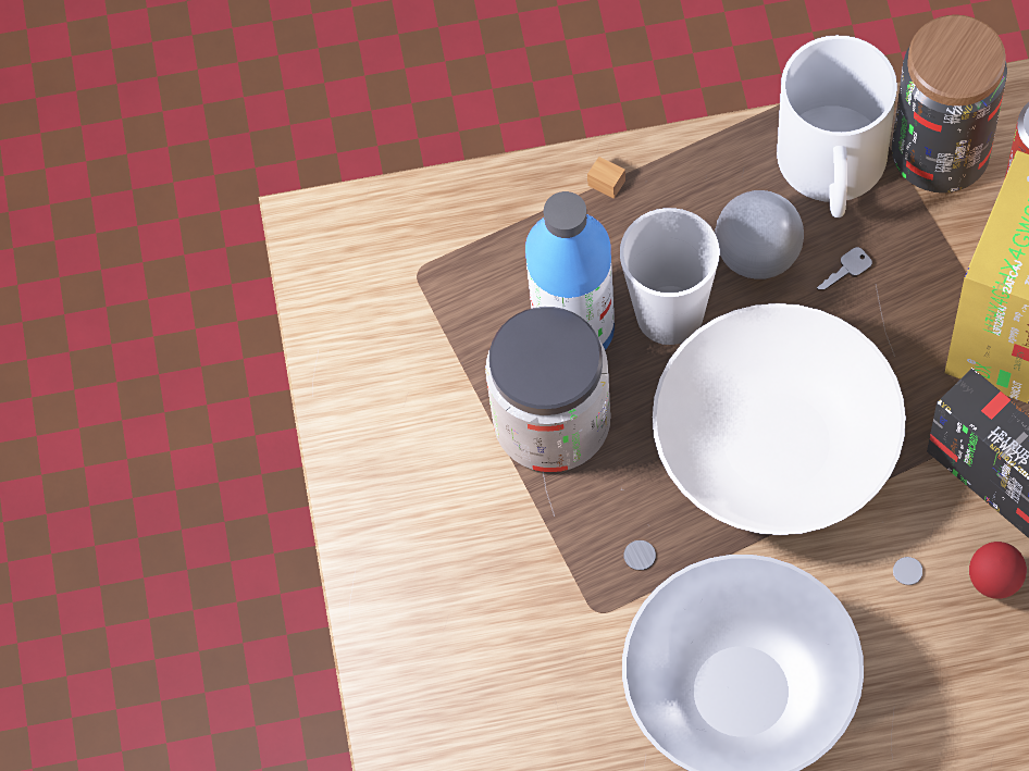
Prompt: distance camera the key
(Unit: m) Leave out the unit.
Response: 2.14

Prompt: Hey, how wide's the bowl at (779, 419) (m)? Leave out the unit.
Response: 0.18

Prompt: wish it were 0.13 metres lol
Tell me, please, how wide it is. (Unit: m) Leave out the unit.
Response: 0.18

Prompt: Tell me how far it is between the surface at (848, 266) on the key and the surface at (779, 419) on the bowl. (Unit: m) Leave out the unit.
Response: 0.14

